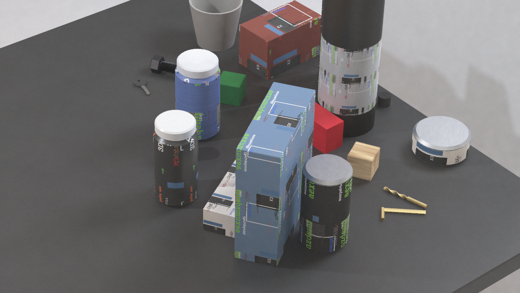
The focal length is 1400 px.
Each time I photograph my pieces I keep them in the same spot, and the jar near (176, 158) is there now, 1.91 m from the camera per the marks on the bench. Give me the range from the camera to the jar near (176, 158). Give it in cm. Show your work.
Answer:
Depth = 191.0 cm (given)
Answer: 191.0 cm
